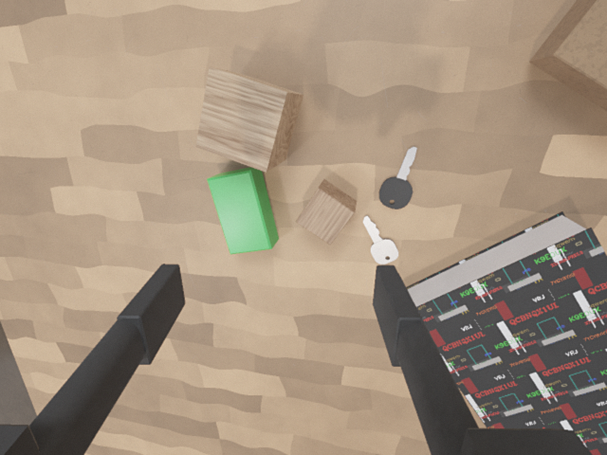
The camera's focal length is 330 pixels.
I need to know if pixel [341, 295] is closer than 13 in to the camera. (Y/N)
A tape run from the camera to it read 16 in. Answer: N
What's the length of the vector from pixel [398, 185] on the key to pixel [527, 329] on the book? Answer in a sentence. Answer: In the real scene, pixel [398, 185] on the key and pixel [527, 329] on the book are separated by 7 in, point to point.
